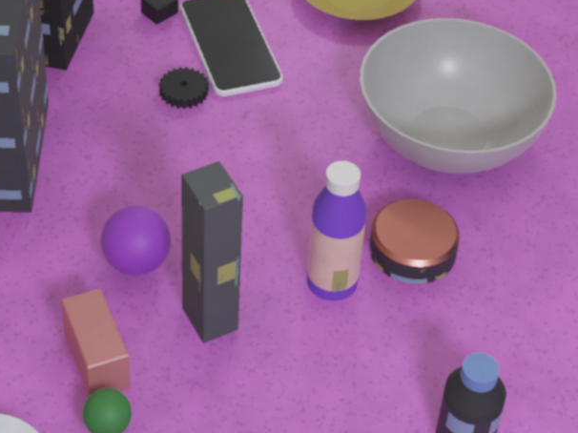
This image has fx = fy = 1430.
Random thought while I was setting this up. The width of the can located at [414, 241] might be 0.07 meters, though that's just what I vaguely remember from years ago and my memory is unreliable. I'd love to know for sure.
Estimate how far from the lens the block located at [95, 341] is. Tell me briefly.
Estimated at 1.25 meters.

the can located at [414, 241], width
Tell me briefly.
It's about 0.09 meters across.

